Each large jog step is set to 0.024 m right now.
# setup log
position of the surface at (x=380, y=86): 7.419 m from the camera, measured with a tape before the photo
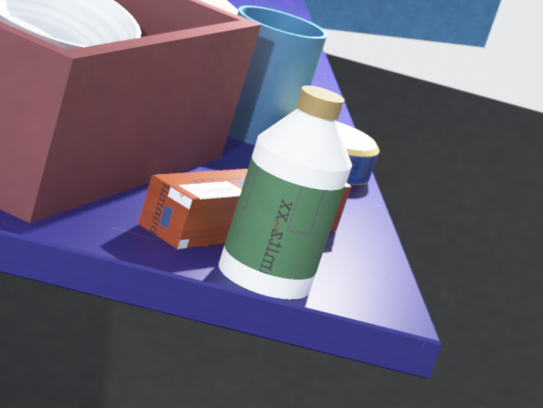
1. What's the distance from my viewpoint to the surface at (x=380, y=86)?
7.419 m
